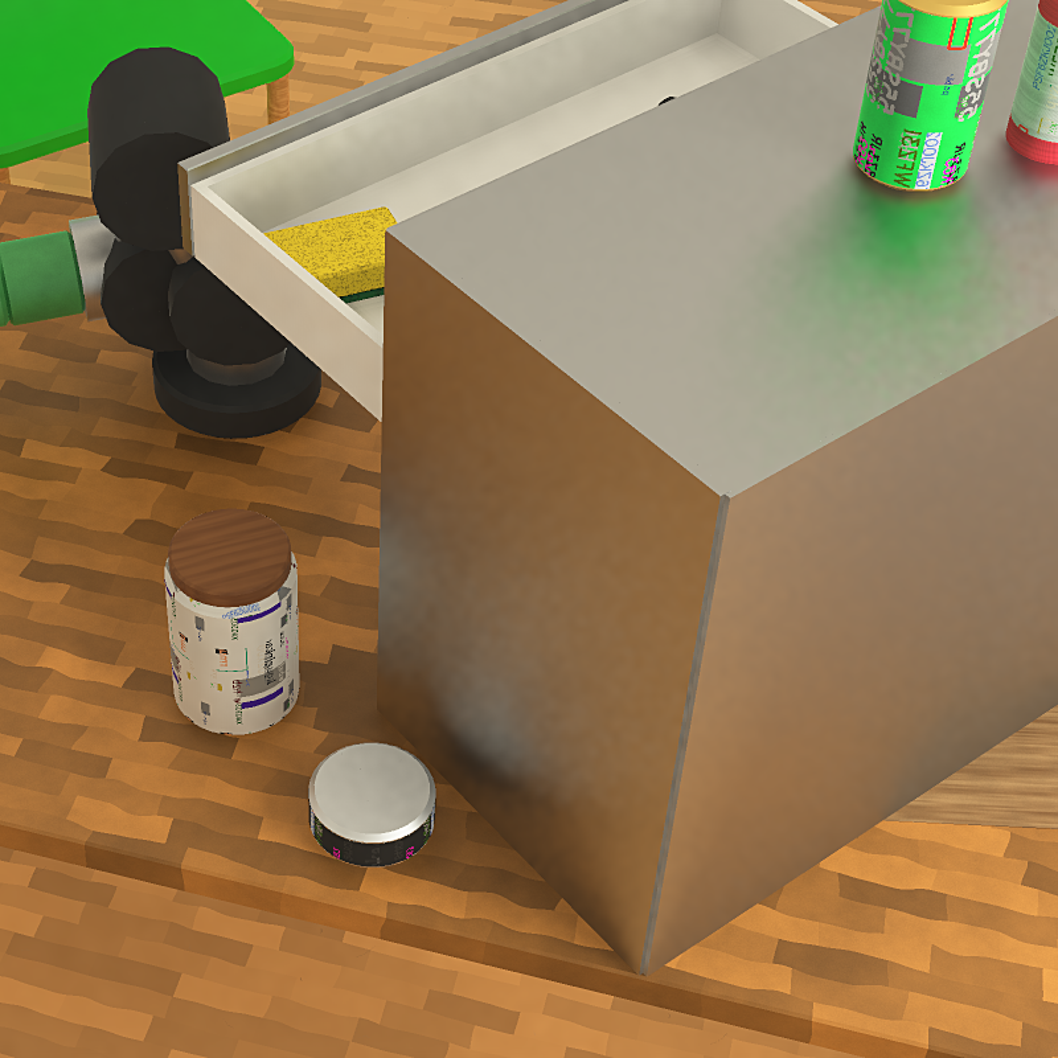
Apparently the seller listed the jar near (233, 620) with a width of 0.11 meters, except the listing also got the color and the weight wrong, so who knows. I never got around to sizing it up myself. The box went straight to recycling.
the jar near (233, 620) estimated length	0.16 meters
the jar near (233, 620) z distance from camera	1.42 meters
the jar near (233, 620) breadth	0.09 meters
